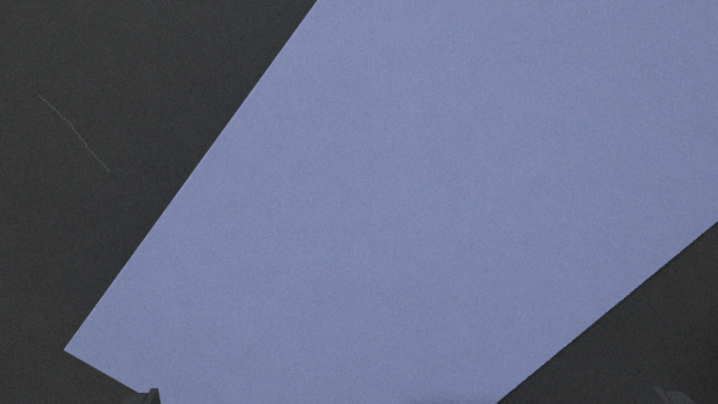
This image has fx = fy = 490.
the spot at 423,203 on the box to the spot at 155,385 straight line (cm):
10.9
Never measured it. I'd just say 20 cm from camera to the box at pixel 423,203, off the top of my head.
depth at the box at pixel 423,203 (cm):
13.8
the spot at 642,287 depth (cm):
17.1
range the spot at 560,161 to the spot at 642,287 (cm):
7.1
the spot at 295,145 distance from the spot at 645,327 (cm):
14.2
